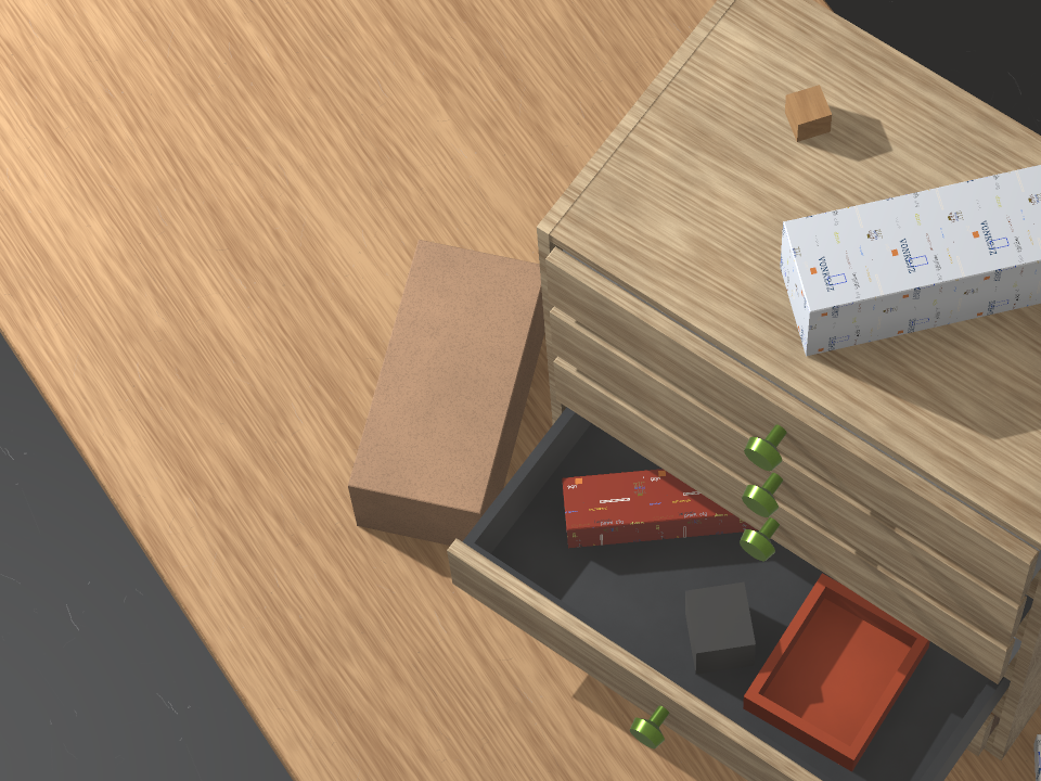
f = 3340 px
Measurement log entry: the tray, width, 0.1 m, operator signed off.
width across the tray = 0.1 m
